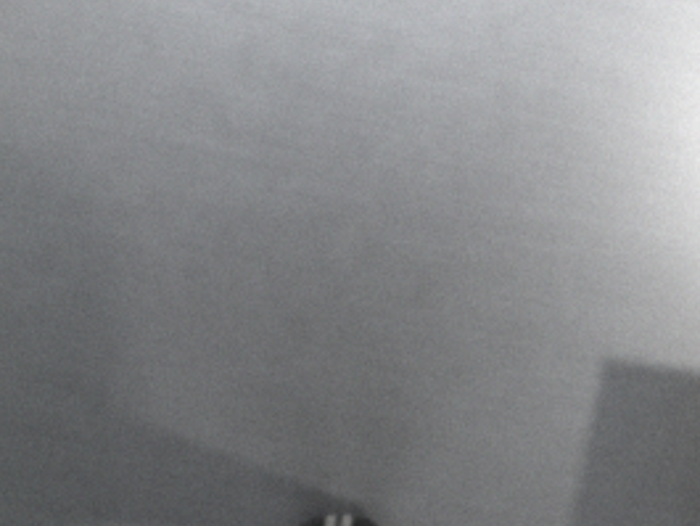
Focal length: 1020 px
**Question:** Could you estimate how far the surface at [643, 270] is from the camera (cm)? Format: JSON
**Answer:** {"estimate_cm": 10.9}

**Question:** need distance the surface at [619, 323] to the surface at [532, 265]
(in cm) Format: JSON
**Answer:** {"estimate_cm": 1.2}

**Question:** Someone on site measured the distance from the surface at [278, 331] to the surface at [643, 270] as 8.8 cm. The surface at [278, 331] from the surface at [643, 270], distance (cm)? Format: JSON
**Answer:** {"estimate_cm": 8.8}

